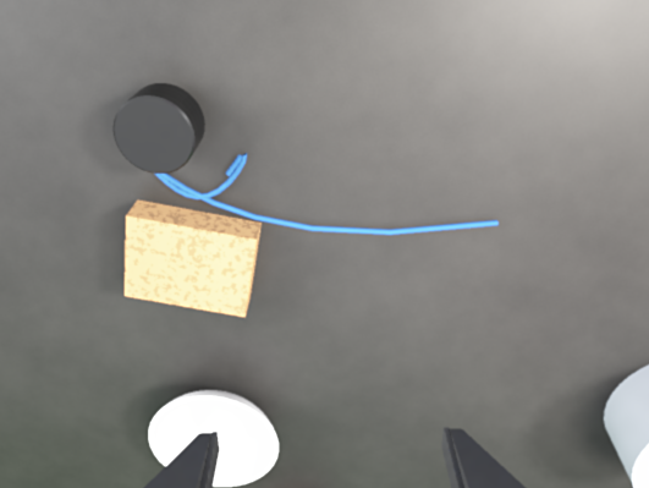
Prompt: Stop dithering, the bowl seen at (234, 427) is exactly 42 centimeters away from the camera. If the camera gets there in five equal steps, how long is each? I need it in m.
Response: 0.084 m

